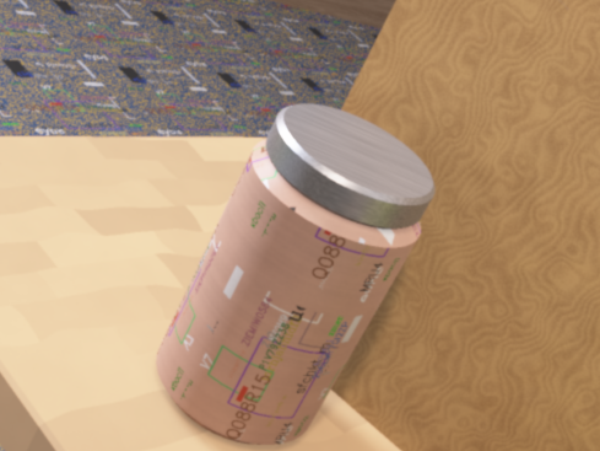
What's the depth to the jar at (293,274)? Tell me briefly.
Looks like 17.2 inches.

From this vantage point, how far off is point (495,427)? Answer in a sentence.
Point (495,427) sits about 19.7 inches away.

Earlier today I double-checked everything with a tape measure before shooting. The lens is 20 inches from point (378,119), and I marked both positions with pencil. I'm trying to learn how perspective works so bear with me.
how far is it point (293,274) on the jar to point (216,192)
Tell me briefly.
9.3 inches

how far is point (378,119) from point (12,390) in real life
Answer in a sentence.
It comes to 7.7 inches.

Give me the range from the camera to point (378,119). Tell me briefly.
20 inches.

